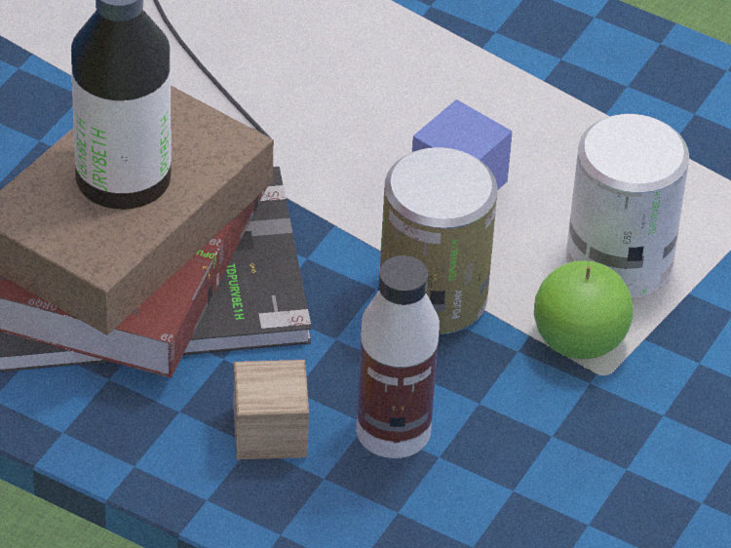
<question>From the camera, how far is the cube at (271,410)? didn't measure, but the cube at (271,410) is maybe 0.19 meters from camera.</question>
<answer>I'd say 2.1 meters.</answer>
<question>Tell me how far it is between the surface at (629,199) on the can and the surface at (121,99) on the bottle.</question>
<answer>Somewhere around 0.34 meters.</answer>
